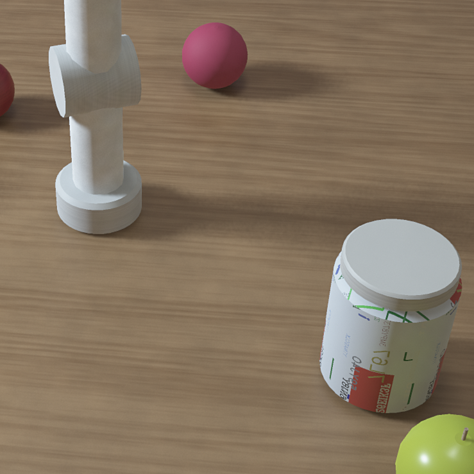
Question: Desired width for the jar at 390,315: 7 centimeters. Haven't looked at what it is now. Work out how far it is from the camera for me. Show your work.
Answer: Physical span ≈ 8.3 cm
Opposite edges: (328, 300), (450, 330)
Apparent span = √((450 - 328)² + (330 - 300)²) = 126 px
Focal length ≈ 1050 px
Depth = focal length · physical span / apparent span = 1050 · 8.3 / 126 = 69.2 cm
